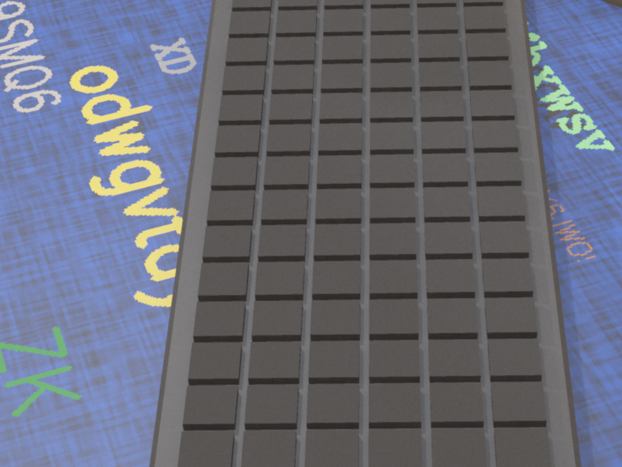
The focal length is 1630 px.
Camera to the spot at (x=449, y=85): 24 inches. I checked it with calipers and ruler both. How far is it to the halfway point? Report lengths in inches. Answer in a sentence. Going by the figure you gave, it's 12 inches.
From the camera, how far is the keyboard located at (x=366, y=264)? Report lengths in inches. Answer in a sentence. The depth of the keyboard located at (x=366, y=264) is 21.3 inches.
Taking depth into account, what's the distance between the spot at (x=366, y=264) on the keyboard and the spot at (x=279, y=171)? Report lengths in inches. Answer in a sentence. In the real scene, the spot at (x=366, y=264) on the keyboard and the spot at (x=279, y=171) are separated by 2.2 inches, point to point.
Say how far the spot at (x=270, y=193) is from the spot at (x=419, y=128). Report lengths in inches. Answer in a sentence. The vector from the spot at (x=270, y=193) to the spot at (x=419, y=128) has a length of 2.6 inches.
